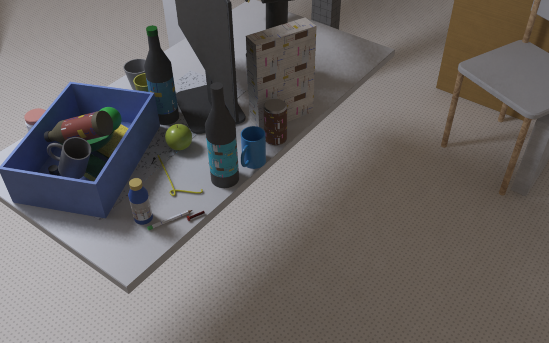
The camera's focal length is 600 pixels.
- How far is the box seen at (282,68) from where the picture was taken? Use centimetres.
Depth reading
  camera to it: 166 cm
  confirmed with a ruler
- It's 166 cm.
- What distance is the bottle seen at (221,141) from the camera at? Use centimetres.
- 149 cm.
